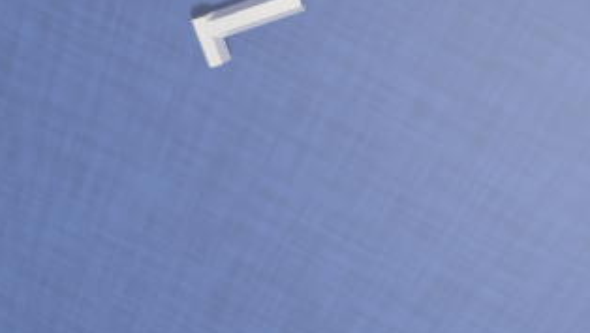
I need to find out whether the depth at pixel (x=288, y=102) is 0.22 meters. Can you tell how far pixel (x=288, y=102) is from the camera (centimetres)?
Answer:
30.1 cm.
